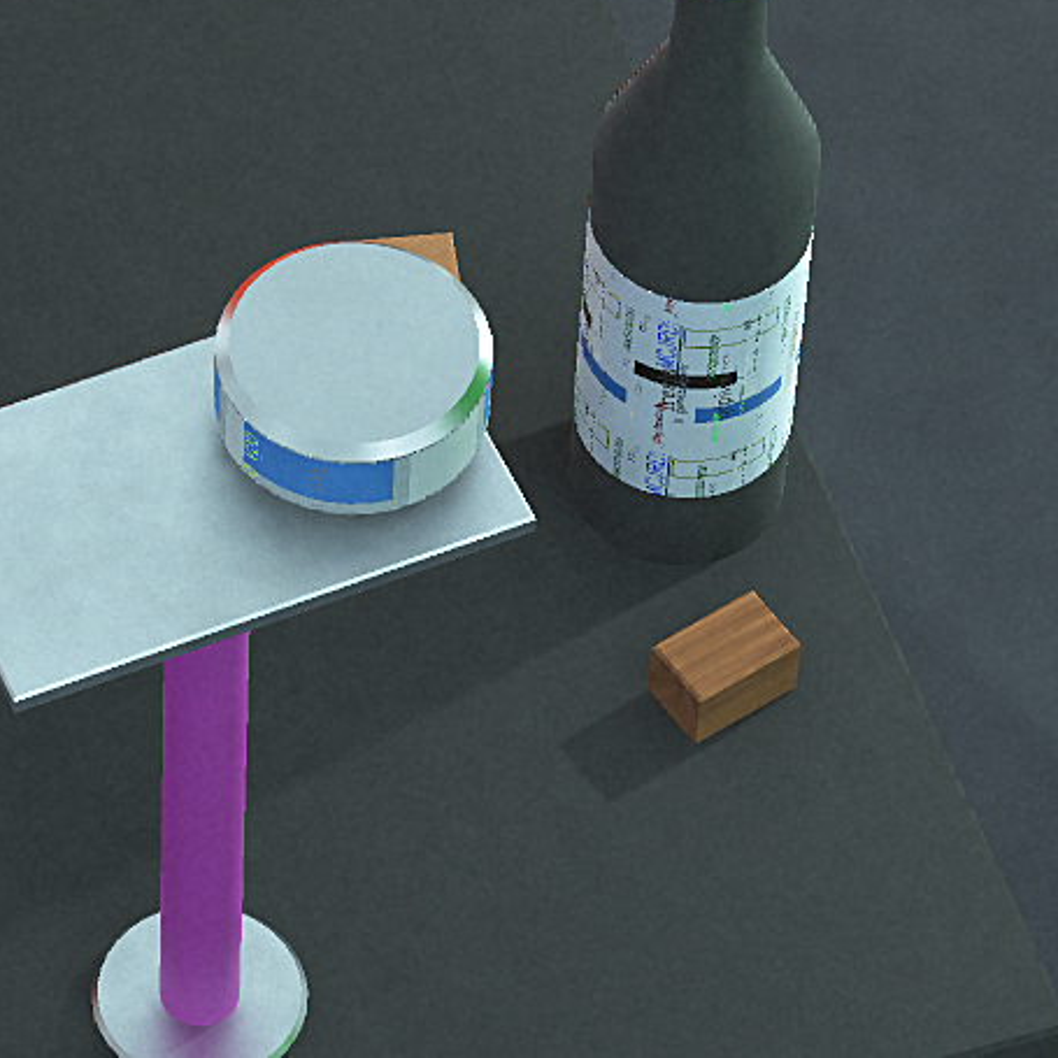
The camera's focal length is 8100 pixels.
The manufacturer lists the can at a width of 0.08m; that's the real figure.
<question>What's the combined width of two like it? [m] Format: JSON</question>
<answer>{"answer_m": 0.16}</answer>
